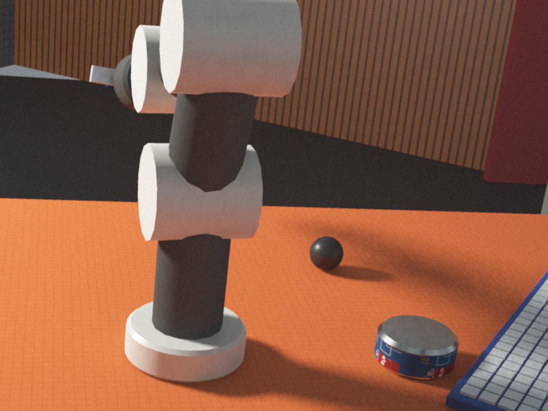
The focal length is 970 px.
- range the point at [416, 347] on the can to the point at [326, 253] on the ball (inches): 9.8
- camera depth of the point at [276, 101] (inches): 188.9
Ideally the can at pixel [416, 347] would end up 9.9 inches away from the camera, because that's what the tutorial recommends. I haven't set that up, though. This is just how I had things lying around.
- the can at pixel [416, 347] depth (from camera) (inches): 38.2
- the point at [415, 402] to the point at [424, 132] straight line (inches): 144.8
